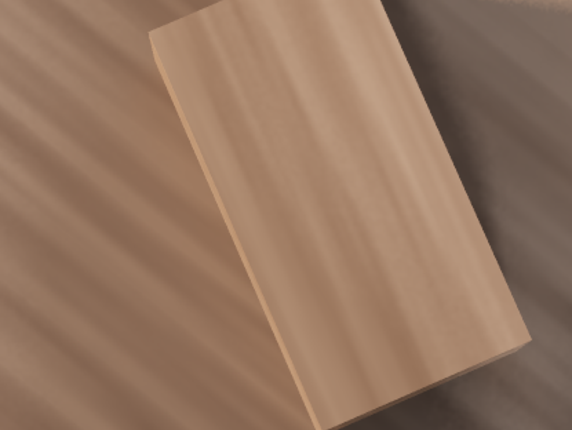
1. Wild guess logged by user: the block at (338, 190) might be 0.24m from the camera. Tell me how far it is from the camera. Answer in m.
Approximately 0.426m
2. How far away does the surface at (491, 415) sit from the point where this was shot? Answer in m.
Approximately 0.449m
